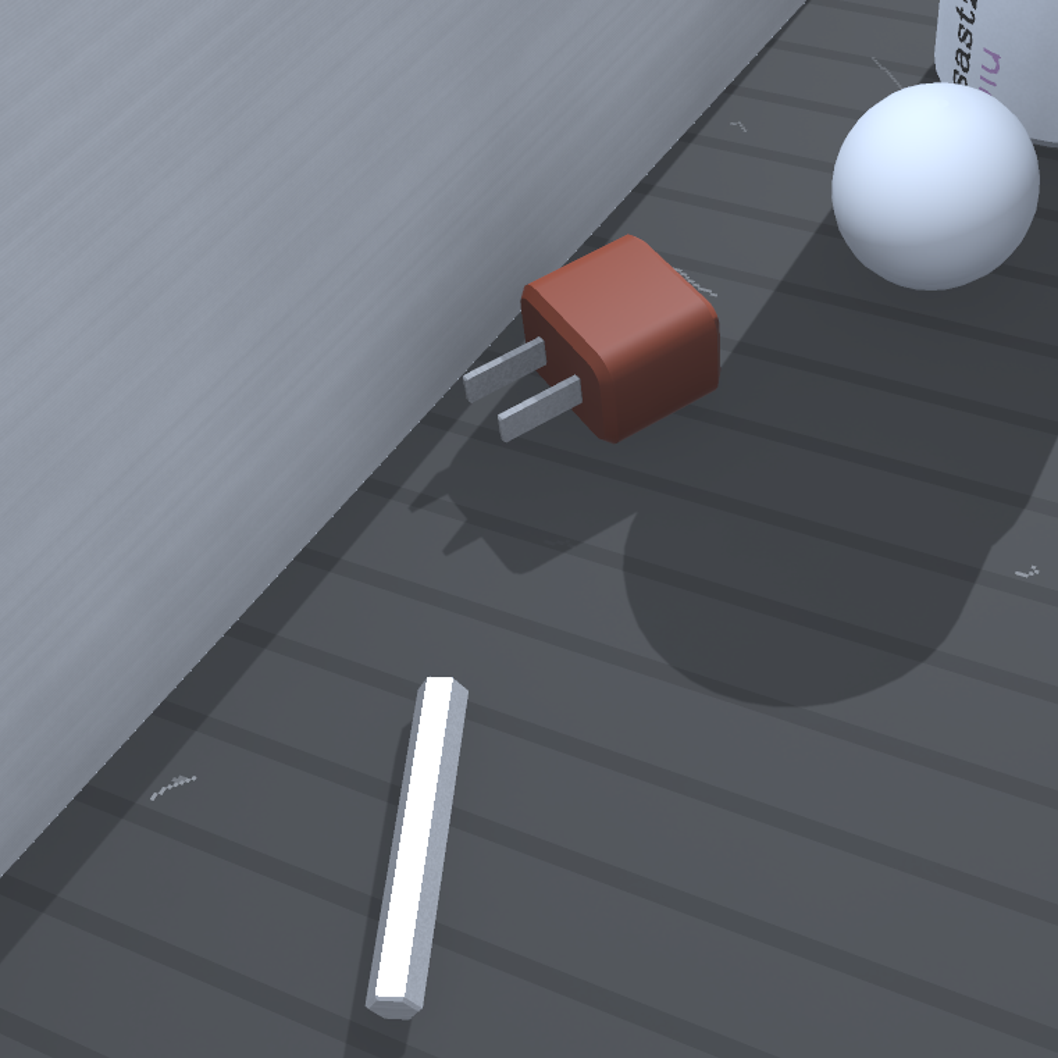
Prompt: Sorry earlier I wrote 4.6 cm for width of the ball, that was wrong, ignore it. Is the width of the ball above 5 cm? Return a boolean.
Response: False

